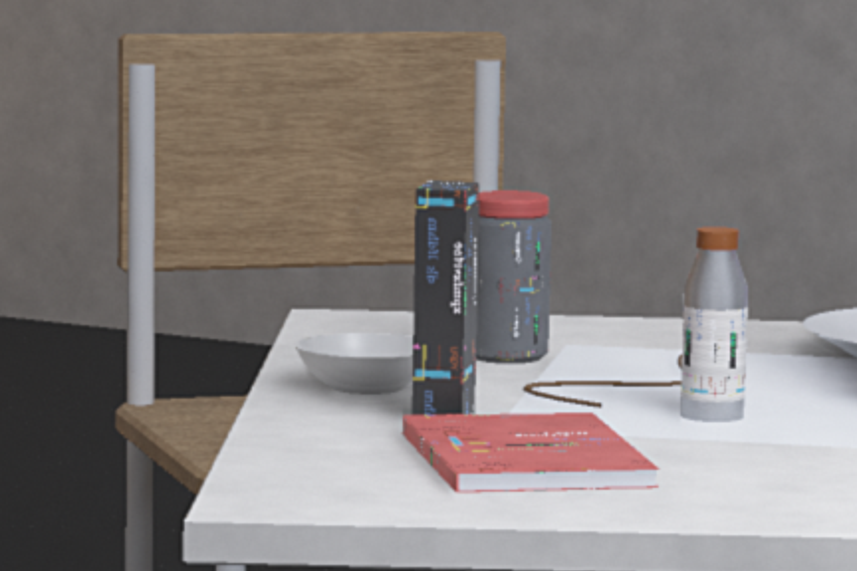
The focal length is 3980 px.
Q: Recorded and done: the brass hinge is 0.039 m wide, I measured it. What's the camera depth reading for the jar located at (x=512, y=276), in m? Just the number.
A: 3.06
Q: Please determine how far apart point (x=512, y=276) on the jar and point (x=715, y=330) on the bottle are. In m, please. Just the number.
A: 0.26
